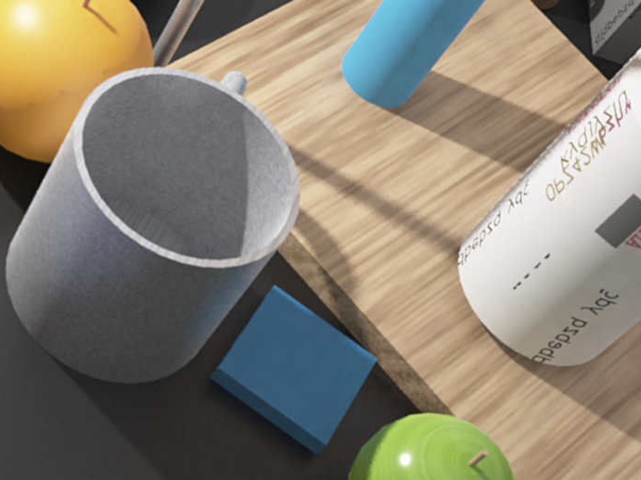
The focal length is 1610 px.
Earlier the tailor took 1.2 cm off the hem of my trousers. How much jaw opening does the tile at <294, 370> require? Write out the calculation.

Distance ~ 65.2 cm
Edges: (242, 331), (348, 407)
Size in the image = sqrt((348 - 242)**2 + (407 - 331)**2) = 130 px
Actual size = distance * size in the image / focal length = 65.2 * 130 / 1610 = 5.3 cm
